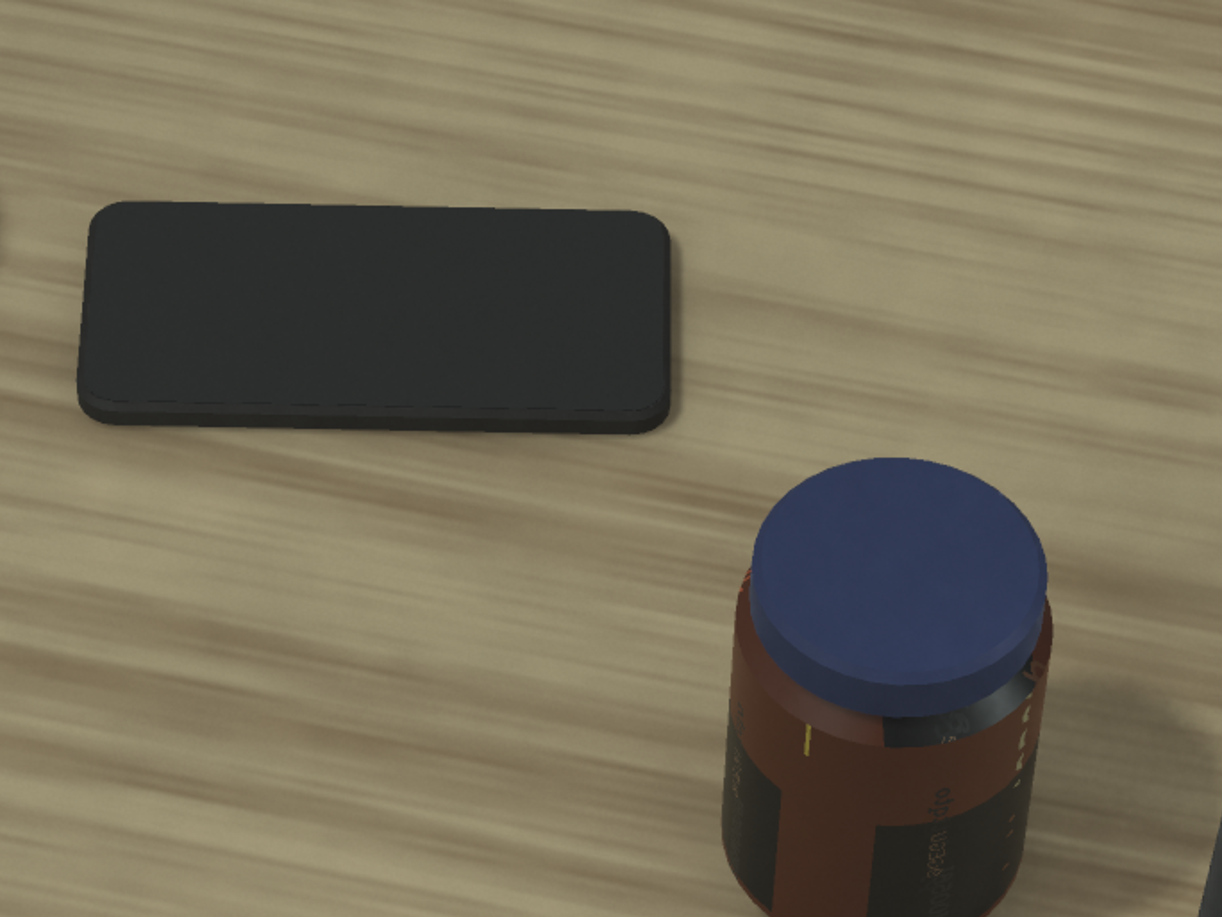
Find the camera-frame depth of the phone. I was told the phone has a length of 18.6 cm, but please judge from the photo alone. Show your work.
Physical size ≈ 14.4 cm
Edge pixels: (82, 312), (671, 323)
Apparent size = √((671 − 82)² + (323 − 312)²) = 589 px
Focal length ≈ 5590 px
Depth = focal length × physical size / apparent size = 5590 × 14.4 / 589 = 136.7 cm
